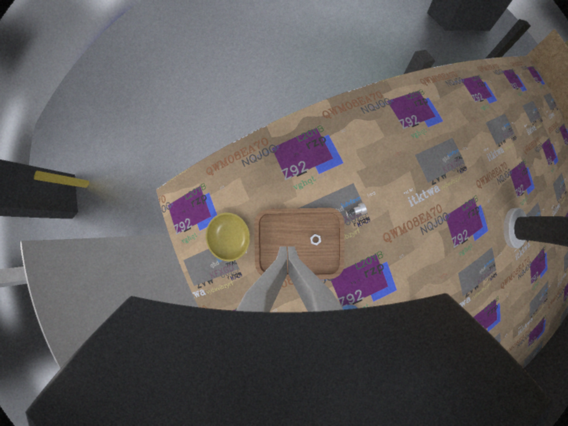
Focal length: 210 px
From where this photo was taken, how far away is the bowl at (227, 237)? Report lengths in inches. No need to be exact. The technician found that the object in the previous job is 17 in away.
15 in
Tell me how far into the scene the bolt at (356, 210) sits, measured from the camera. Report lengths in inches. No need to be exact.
13 in
